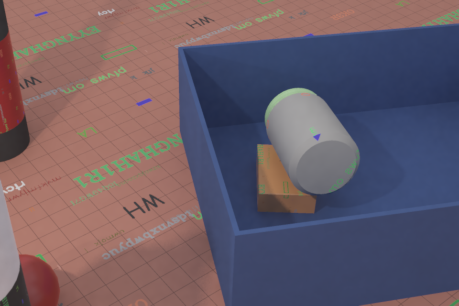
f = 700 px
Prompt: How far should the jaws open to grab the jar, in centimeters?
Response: about 7.2 cm

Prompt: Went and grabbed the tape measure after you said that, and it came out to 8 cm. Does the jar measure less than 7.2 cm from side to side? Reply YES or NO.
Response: NO

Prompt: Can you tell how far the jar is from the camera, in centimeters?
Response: about 75.6 cm

